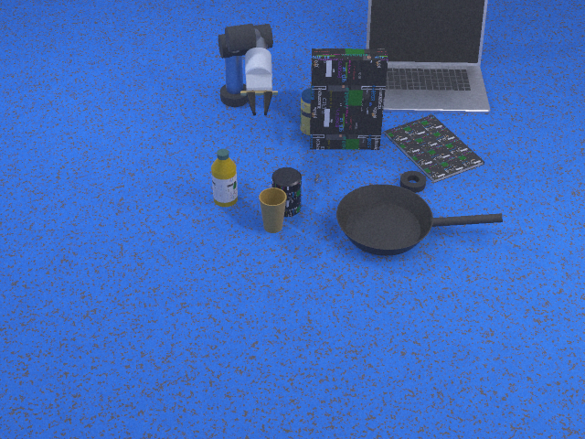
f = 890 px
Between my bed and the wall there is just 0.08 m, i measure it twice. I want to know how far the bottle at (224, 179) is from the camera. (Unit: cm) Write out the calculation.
Real size ≈ 6.0 cm
Opposite edges: (212, 178), (236, 177)
Size in pixels = √((236 - 212)² + (178 - 177)²) = 24 px
Depth = focal length · real size / size in pixels = 890 · 6.0 / 24 = 222.5 cm
